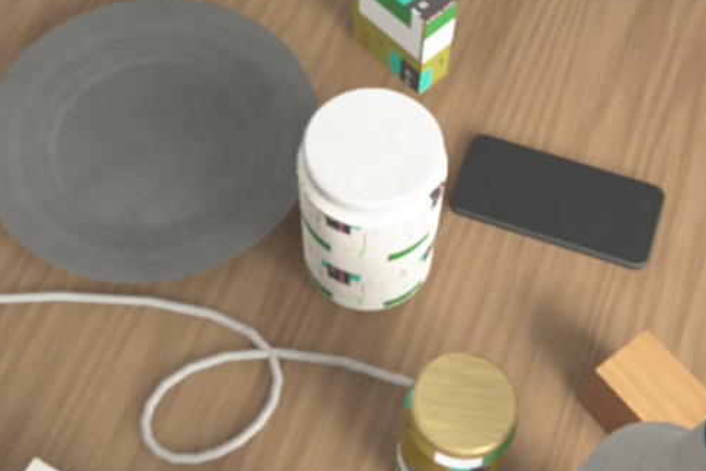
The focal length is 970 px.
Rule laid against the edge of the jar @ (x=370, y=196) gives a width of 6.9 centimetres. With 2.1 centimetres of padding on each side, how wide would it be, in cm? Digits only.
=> 11.1
